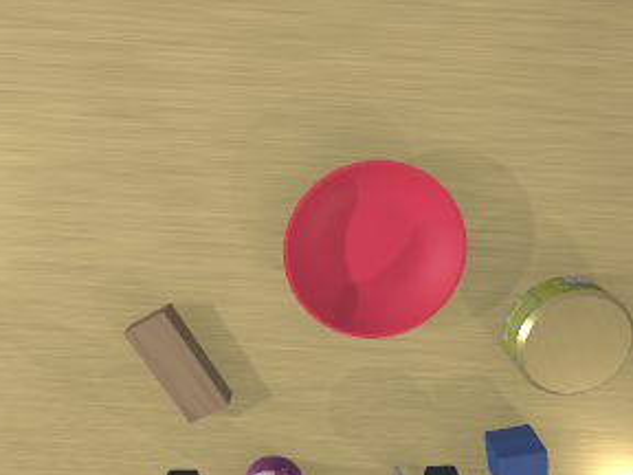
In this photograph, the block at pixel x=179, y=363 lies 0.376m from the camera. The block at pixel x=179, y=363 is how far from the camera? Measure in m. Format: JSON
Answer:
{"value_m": 0.376}
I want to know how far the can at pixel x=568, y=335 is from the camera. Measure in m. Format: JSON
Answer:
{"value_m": 0.351}
